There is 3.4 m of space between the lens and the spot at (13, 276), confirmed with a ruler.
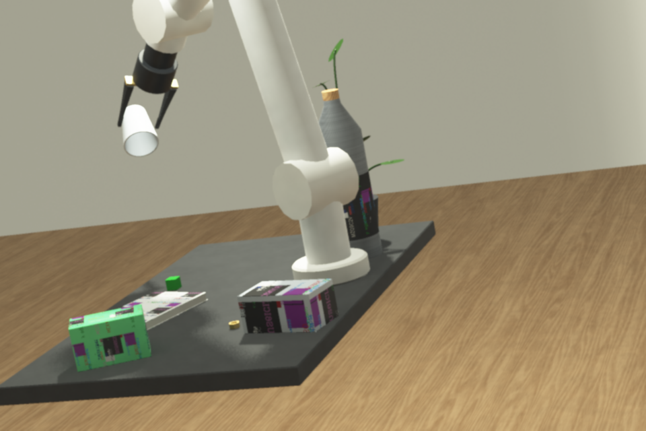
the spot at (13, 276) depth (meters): 3.4
